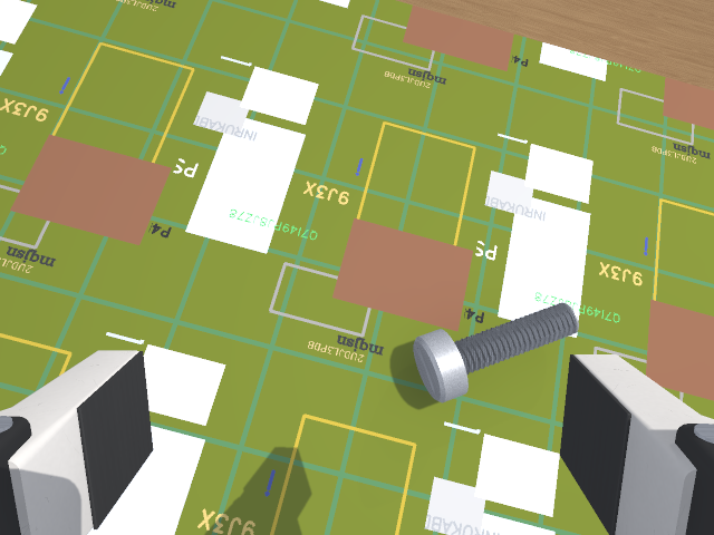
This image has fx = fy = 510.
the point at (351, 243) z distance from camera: 25.7 cm
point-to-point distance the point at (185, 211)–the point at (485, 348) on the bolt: 15.7 cm
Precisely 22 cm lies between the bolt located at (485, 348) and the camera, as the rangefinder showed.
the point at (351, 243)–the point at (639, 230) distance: 15.3 cm
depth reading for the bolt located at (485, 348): 22 cm
